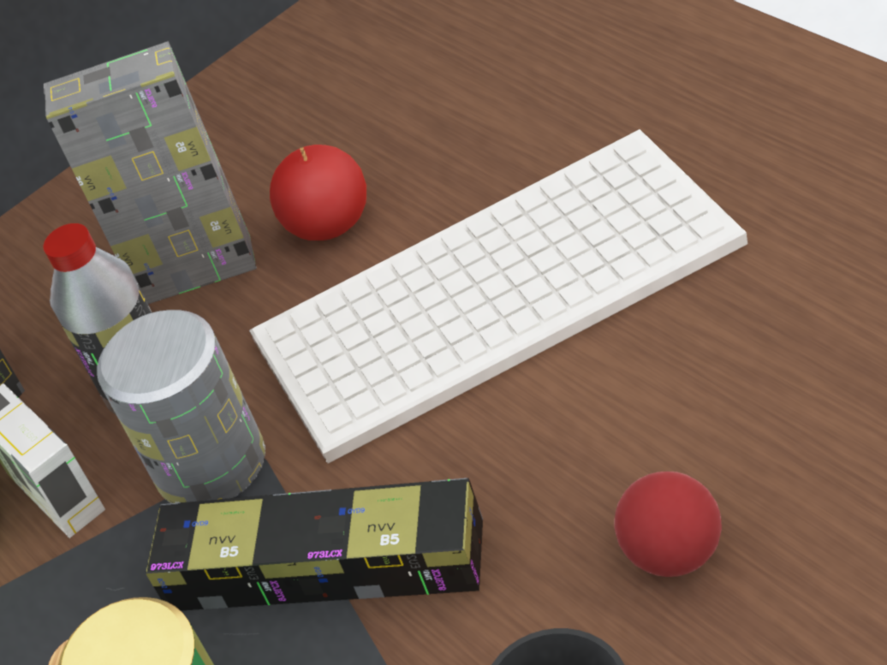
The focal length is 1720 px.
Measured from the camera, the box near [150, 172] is 1141 millimeters away.
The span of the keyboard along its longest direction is 300 millimeters.
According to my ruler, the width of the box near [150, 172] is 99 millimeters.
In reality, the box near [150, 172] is 99 millimeters wide.
